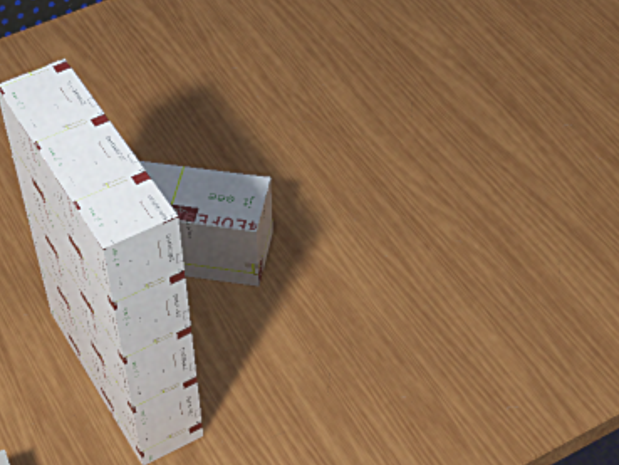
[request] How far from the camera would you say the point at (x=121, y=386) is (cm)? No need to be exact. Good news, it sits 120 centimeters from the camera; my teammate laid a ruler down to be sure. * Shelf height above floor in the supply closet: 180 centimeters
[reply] 120 centimeters
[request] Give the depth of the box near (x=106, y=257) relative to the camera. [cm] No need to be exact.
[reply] 104 centimeters
